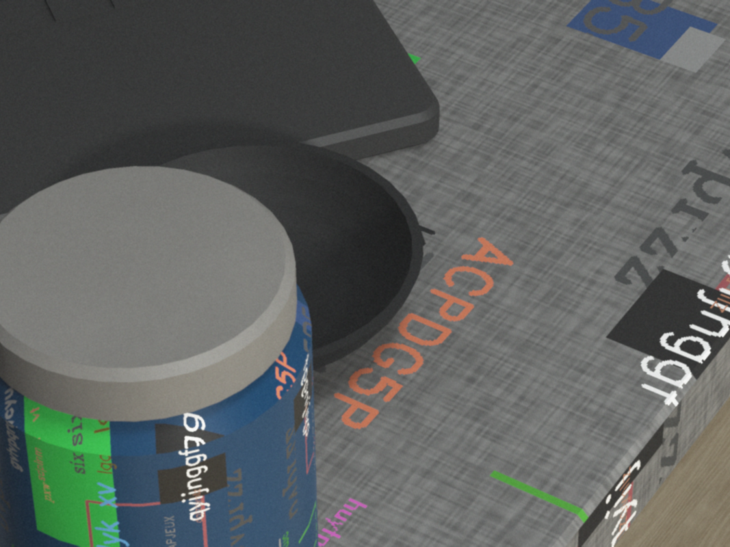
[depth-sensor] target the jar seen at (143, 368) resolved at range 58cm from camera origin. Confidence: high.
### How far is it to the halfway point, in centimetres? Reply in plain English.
That comes to 29cm.

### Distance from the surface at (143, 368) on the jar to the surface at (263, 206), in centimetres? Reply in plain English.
In the real scene, the surface at (143, 368) on the jar and the surface at (263, 206) are separated by 5.8cm, point to point.

